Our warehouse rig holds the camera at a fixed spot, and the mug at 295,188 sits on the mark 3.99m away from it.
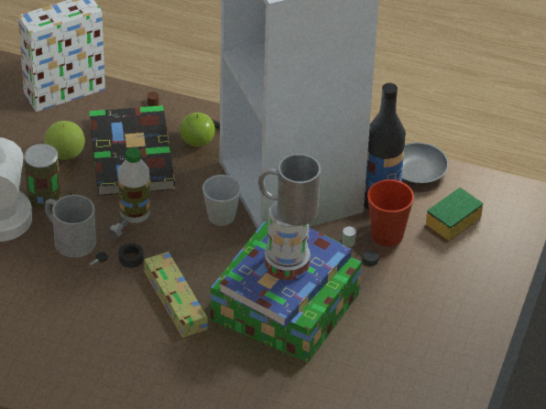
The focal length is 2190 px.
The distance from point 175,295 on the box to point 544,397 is 0.94m.
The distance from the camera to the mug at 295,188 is 3.99m.
